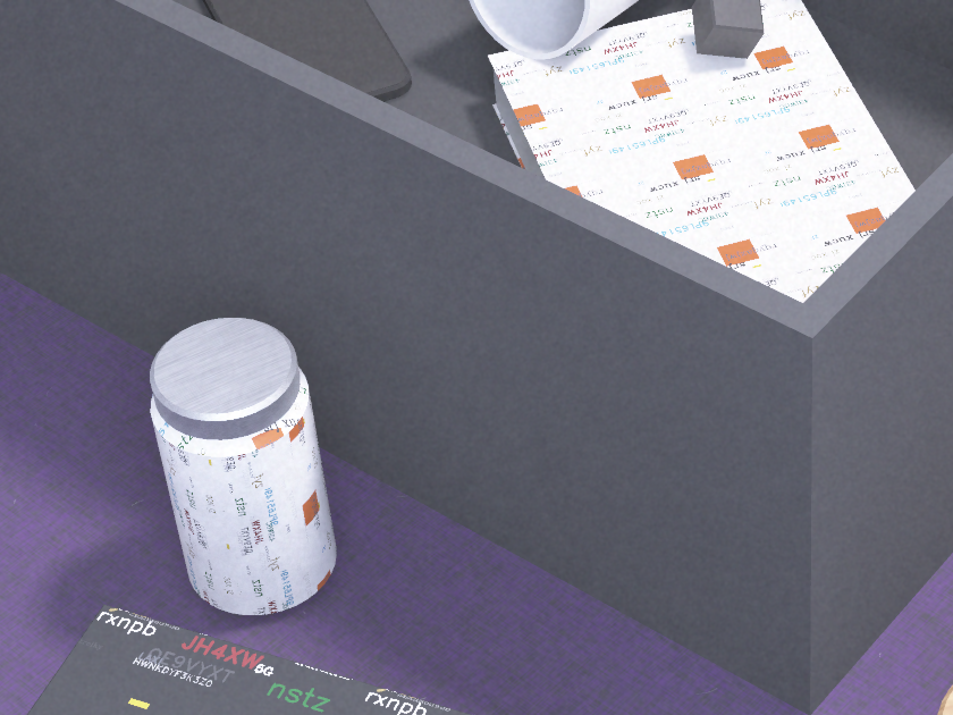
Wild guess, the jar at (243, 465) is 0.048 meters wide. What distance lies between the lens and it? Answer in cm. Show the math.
Physical span ≈ 6.3 cm
Opposite edges: (167, 483), (318, 448)
Apparent span = √((318 - 167)² + (483 - 448)²) = 155 px
Focal length ≈ 2890 px
Depth = focal length × physical span / apparent span = 2890 × 6.3 / 155 = 117.5 cm
